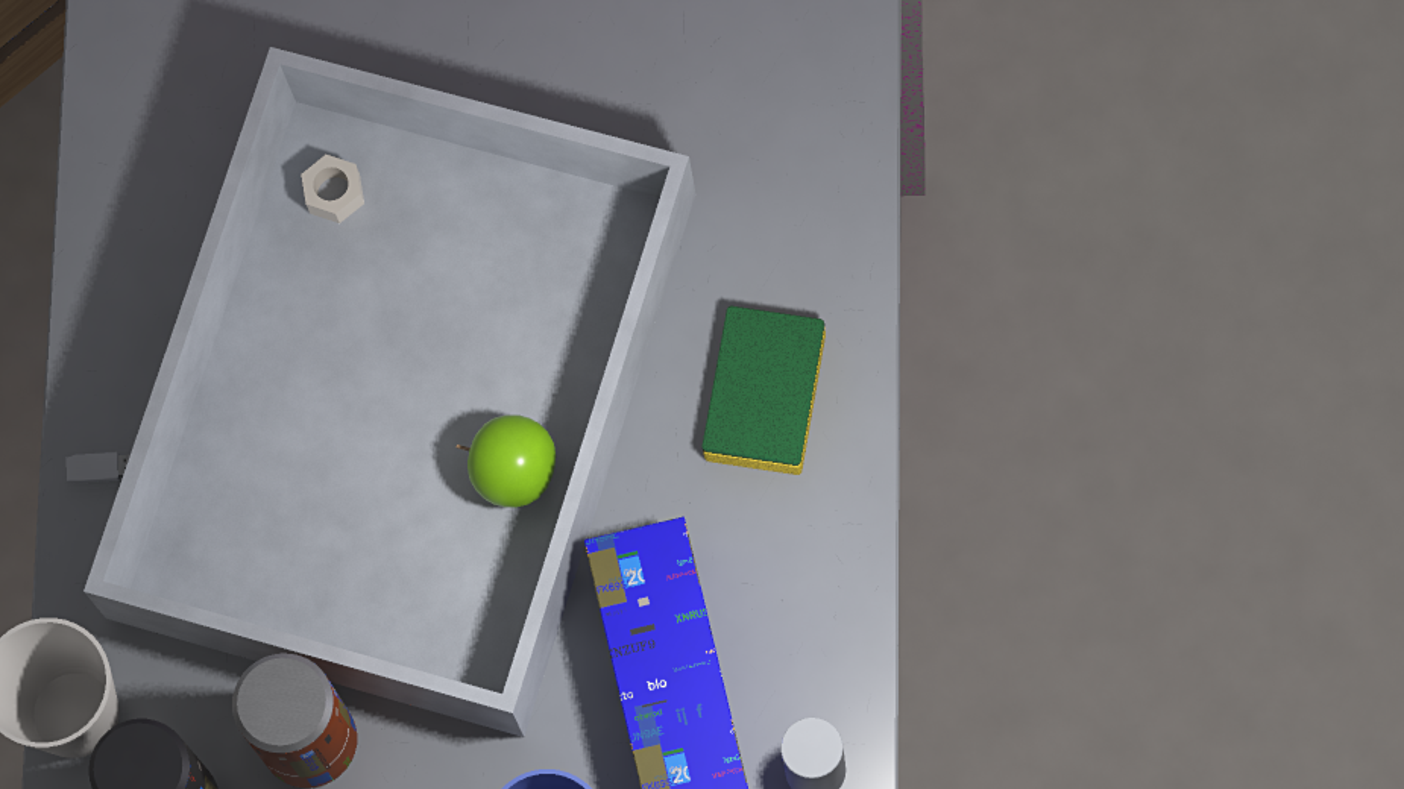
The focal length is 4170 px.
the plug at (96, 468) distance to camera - 2.86m.
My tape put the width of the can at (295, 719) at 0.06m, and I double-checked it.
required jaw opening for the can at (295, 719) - 0.06m.
